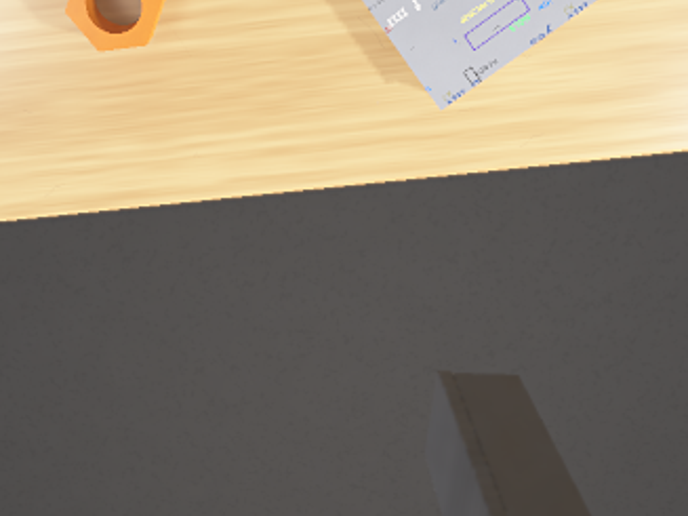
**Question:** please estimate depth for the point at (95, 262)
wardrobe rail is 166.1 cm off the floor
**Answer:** 120.6 cm

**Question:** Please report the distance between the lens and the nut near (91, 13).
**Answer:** 34.8 cm

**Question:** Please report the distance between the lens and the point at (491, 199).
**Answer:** 121.4 cm

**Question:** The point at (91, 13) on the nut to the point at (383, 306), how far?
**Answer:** 97 cm

